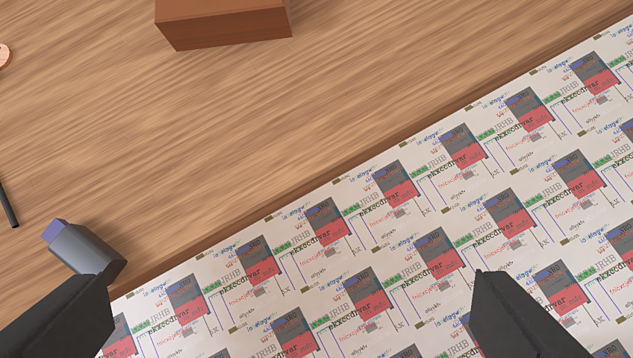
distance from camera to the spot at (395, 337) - 836 mm
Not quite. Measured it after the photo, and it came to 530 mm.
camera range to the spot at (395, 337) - 530 mm
